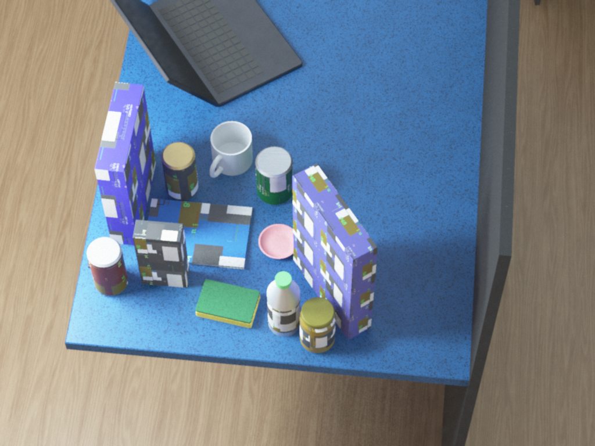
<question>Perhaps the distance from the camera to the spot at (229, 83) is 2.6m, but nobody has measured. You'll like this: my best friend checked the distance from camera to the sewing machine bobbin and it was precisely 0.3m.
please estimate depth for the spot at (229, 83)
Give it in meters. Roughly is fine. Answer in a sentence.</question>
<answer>The depth at the spot at (229, 83) is 3.1m.</answer>
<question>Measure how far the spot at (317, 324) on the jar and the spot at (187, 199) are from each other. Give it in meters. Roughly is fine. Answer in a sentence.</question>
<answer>Between the spot at (317, 324) on the jar and the spot at (187, 199), the distance is 0.4m.</answer>
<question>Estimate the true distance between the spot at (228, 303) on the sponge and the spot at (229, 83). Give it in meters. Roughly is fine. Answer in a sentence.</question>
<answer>The spot at (228, 303) on the sponge and the spot at (229, 83) are 0.5m apart.</answer>
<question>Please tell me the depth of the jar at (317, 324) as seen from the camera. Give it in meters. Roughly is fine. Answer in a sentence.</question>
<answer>The jar at (317, 324) is at a depth of 2.7m.</answer>
